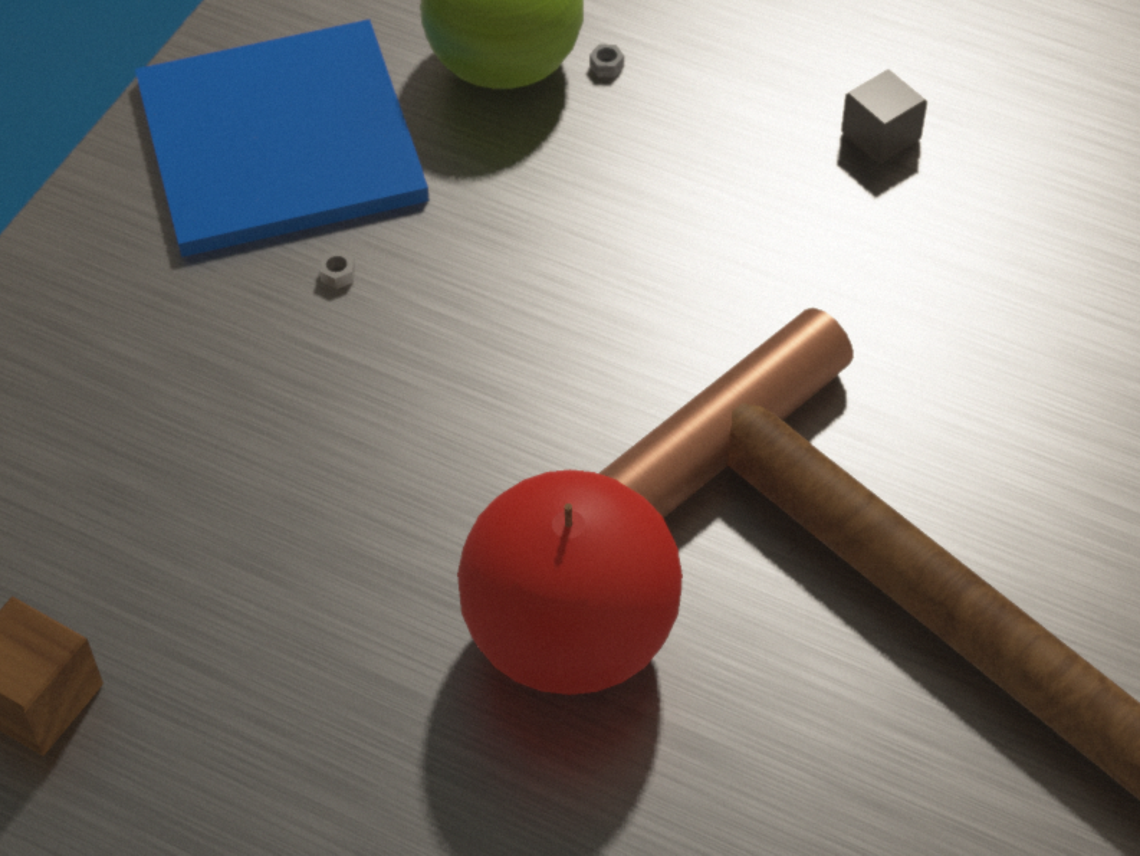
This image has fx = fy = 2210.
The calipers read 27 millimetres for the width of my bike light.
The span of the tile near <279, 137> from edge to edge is 101 millimetres.
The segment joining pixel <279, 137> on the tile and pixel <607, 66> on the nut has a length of 140 millimetres.
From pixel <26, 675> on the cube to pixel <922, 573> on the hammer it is 301 millimetres.
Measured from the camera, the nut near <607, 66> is 927 millimetres away.
